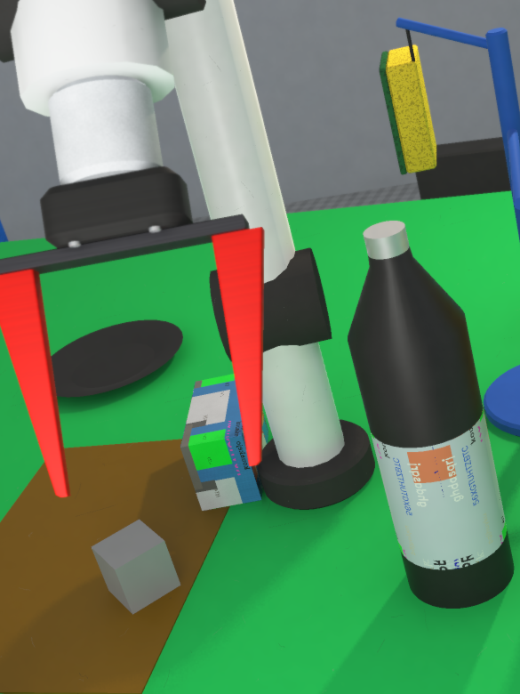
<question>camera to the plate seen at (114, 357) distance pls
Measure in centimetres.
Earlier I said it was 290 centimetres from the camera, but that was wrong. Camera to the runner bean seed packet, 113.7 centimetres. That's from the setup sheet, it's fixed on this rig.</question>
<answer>148.4 centimetres</answer>
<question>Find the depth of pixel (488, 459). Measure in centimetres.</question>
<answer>86.3 centimetres</answer>
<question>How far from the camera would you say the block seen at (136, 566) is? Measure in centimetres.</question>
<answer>98.8 centimetres</answer>
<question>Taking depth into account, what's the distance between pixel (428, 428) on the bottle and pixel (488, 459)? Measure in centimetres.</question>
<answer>7 centimetres</answer>
